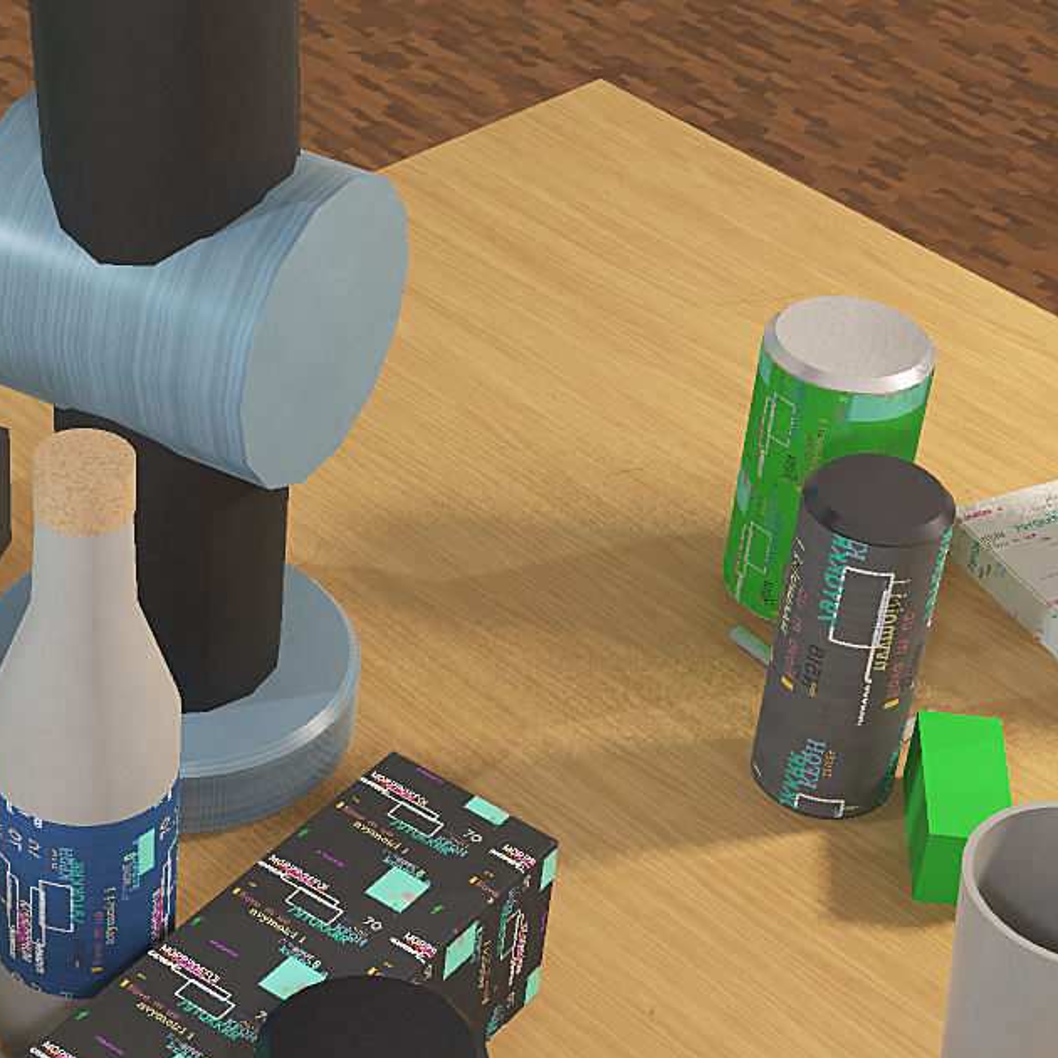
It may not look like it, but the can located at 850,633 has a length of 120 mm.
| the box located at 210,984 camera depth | 762 mm. |
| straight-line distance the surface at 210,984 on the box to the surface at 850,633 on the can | 238 mm. |
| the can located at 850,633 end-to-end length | 120 mm. |
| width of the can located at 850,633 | 45 mm. |
